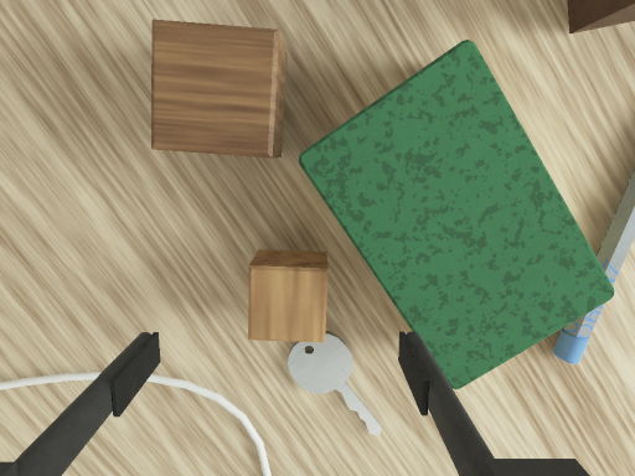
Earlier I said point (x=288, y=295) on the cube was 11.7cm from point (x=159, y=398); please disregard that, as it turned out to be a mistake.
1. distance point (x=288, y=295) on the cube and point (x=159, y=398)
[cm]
8.9
